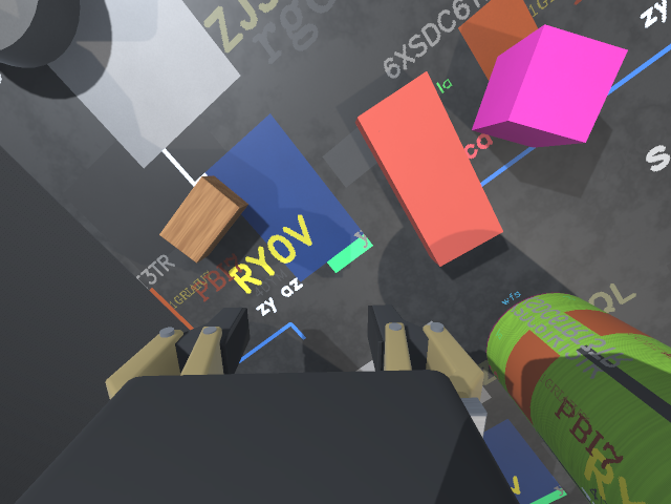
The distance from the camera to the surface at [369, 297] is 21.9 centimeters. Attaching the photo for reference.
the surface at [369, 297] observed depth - 21.9 centimeters
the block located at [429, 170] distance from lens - 17.3 centimeters
